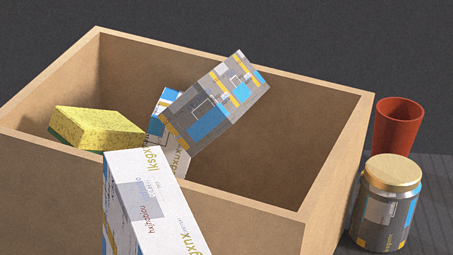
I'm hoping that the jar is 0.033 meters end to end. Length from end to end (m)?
~0.134 meters.
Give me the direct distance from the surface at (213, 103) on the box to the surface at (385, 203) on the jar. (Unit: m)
~0.308 meters.
